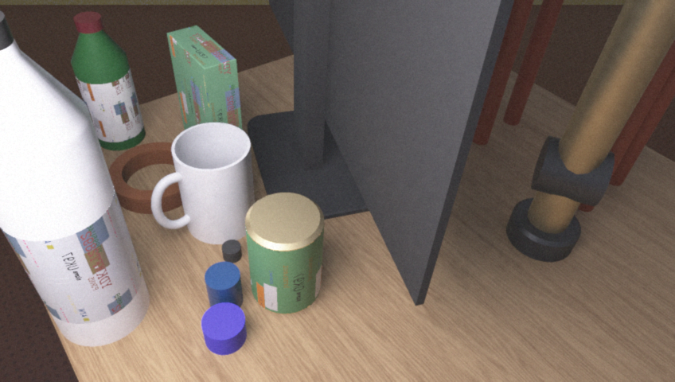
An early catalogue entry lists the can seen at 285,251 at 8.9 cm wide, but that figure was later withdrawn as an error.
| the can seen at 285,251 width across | 6.9 cm. |
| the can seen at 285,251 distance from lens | 46.8 cm. |
